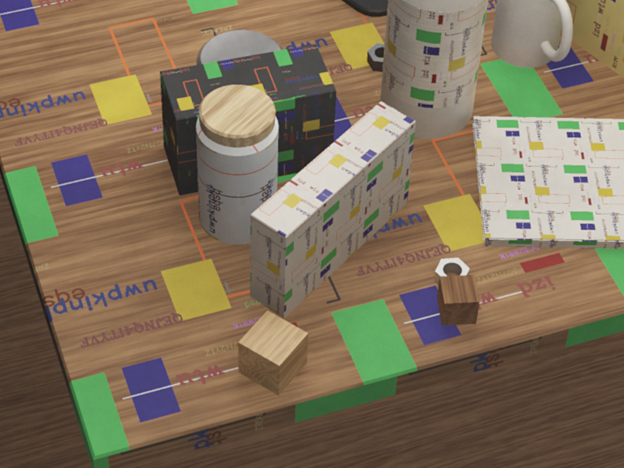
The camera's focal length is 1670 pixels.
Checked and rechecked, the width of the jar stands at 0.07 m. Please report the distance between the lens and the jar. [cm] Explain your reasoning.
Real size = 7.0 cm (given)
Opposite edges: (198, 164), (277, 164)
Size in the image = 277 − 198 = 79 px
Depth = focal length × real size / size in the image = 1670 × 7.0 / 79 = 148.0 cm
